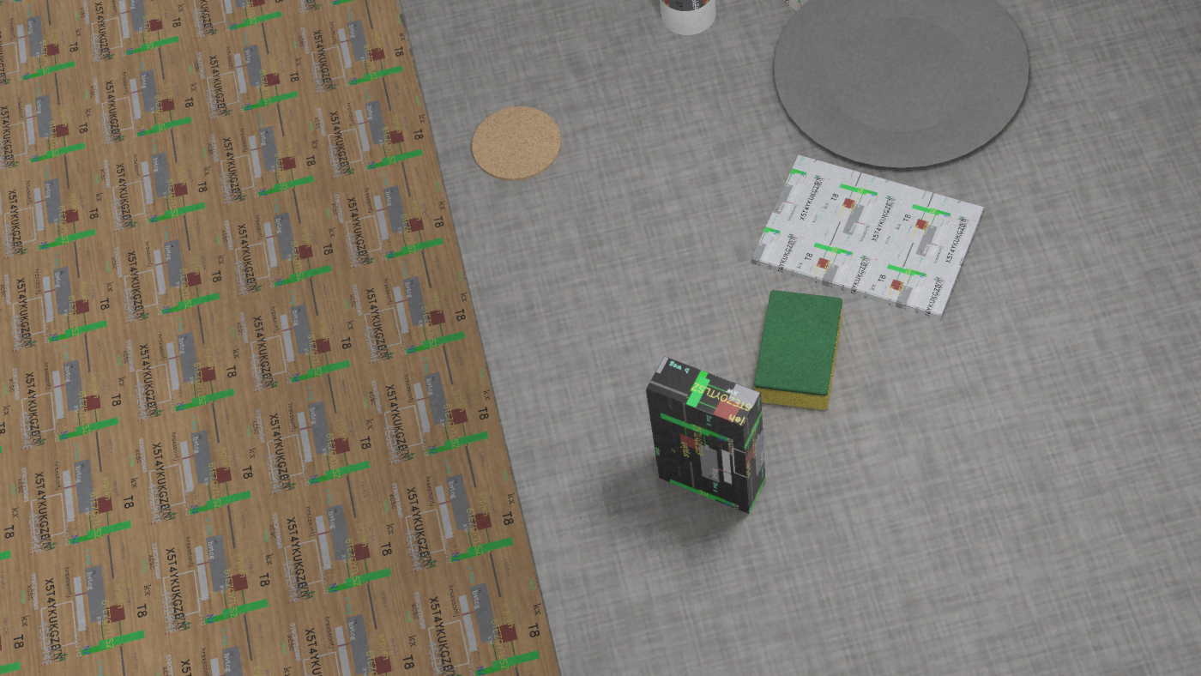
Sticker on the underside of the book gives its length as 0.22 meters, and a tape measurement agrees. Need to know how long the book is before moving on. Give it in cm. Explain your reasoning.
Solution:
Physical size = 22.0 cm (as stated)
No estimate is needed, so the answer is 22.0 cm.
